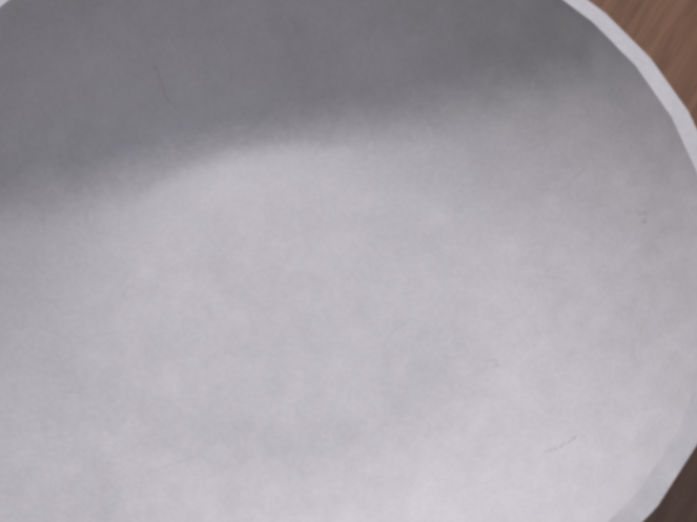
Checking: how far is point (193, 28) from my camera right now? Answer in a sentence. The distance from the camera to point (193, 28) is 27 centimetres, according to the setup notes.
That's 27 centimetres.

